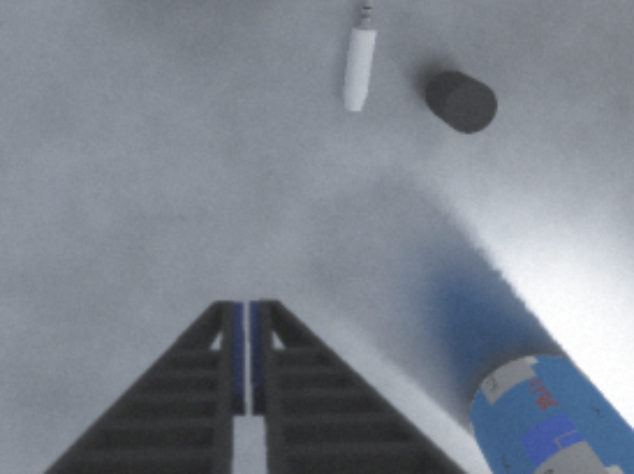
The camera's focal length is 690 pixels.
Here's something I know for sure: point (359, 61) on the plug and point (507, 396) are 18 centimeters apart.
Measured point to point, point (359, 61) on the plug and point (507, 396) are 18 centimeters apart.
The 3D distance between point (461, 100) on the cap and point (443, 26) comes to 3.9 centimeters.
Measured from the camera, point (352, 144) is 31.9 centimeters away.
